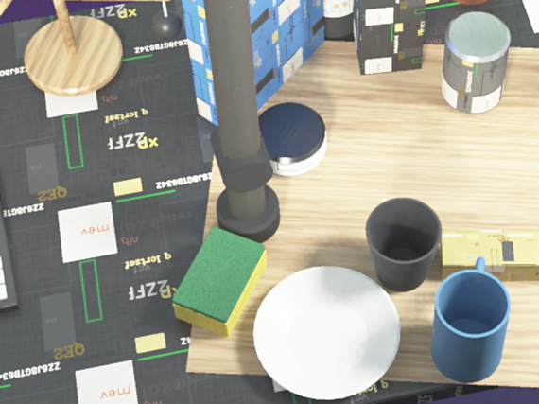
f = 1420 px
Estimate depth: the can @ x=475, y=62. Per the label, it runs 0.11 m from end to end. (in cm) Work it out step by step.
Actual size ~ 11.0 cm (as stated)
Edges: (468, 114), (480, 12)
Apparent size = sqrt((480 - 468)**2 + (114 - 12)**2) = 103 px
Distance from the camera = focal length * actual size / apparent size = 1420 * 11.0 / 103 = 151.7 cm
